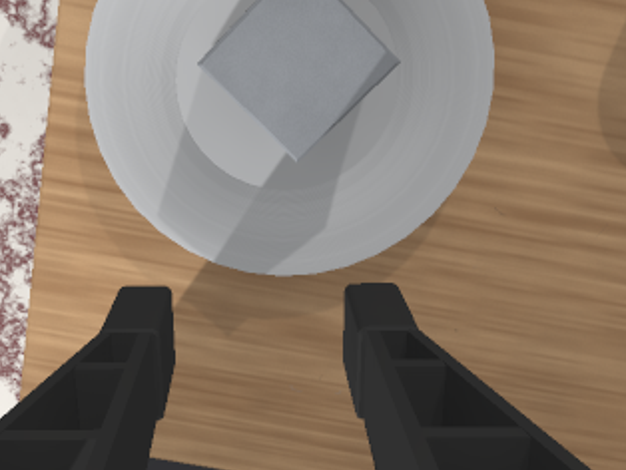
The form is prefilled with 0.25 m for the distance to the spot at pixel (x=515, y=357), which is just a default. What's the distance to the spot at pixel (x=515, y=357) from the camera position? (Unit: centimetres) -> Looks like 38.5 centimetres.
